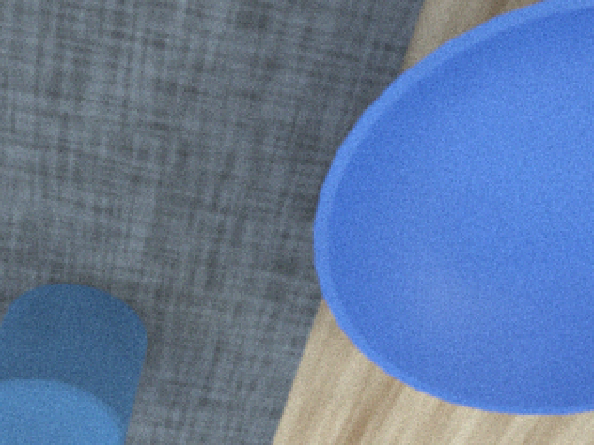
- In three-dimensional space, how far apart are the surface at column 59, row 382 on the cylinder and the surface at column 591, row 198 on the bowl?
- My estimate is 0.137 m.
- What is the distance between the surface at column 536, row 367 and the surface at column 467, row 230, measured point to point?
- My estimate is 0.044 m.
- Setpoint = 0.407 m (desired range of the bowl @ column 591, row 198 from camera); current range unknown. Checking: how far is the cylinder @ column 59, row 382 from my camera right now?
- I'd say 0.204 m.
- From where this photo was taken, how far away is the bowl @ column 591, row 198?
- Somewhere near 0.202 m.
